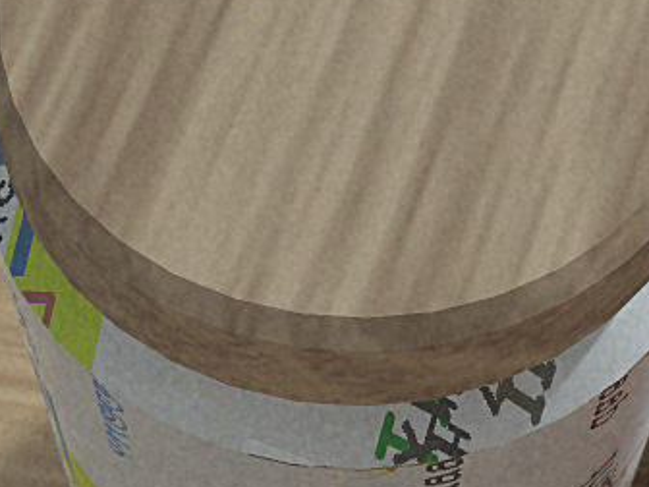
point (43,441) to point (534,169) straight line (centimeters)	14.5
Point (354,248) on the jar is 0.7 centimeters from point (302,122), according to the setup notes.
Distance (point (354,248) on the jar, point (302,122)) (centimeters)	0.7
